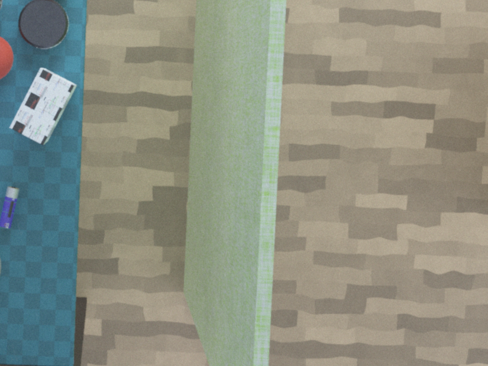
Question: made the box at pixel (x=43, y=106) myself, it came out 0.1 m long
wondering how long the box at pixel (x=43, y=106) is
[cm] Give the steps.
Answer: Real span ≈ 10.0 cm (given)
So the length is 10.0 cm.
